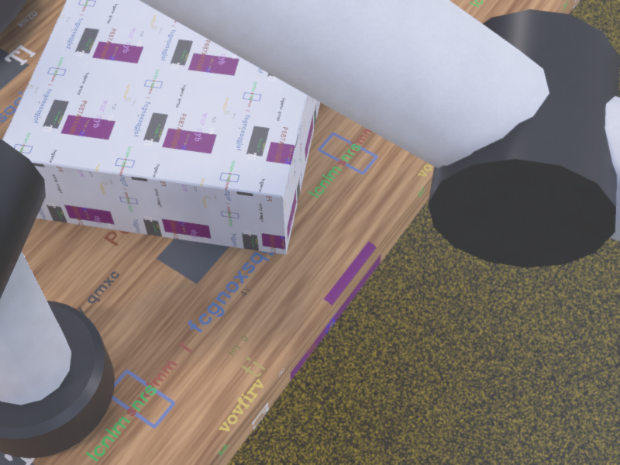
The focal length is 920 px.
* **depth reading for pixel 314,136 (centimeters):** 57.9
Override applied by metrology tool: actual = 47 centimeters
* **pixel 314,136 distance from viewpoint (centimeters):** 47
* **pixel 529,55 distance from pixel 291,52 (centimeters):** 7.2
